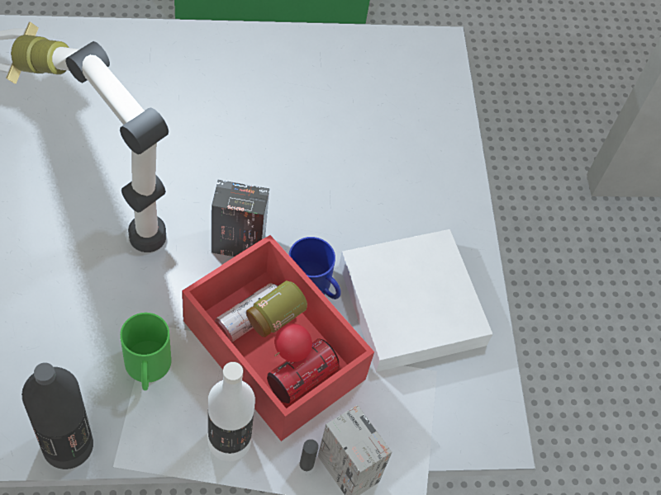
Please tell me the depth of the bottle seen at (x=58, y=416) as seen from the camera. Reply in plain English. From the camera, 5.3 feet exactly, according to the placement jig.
Along the camera's viewing axis, the bottle seen at (x=58, y=416) is 5.3 feet out.
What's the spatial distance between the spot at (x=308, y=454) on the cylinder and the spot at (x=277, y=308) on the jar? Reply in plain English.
The vector from the spot at (x=308, y=454) on the cylinder to the spot at (x=277, y=308) on the jar has a length of 0.9 feet.
